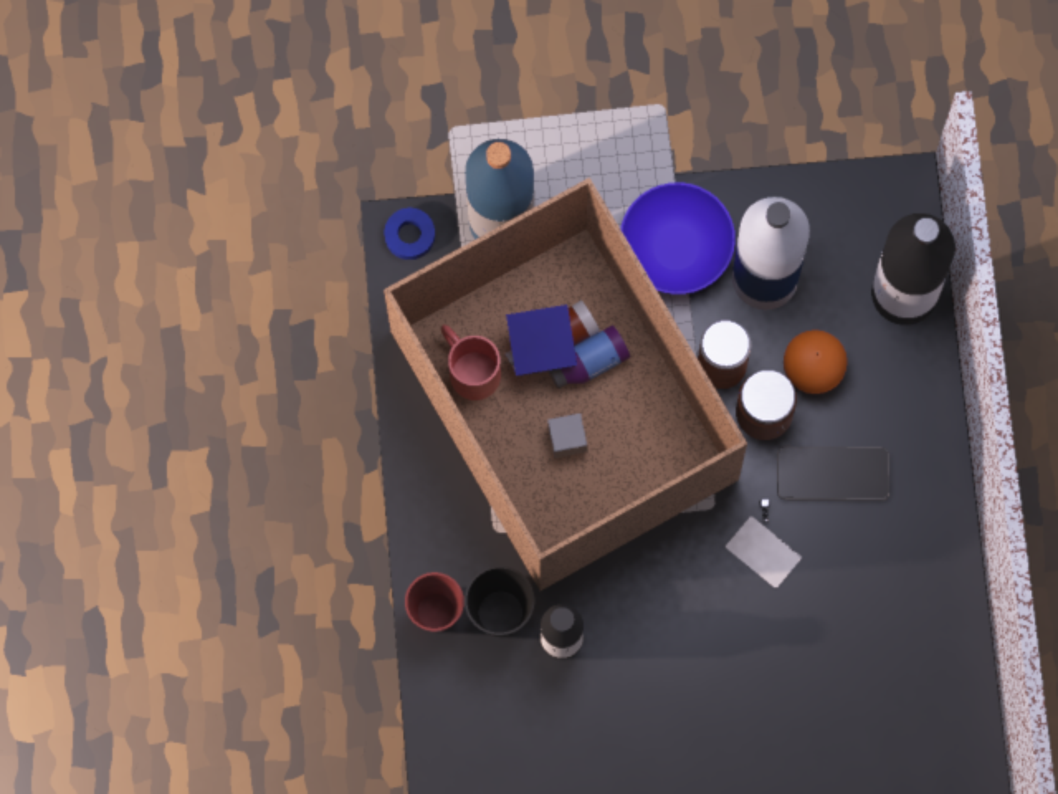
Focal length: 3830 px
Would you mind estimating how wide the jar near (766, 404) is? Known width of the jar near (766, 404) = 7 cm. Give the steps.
Real span ≈ 7.0 cm (given)
So the width is 7.0 cm.
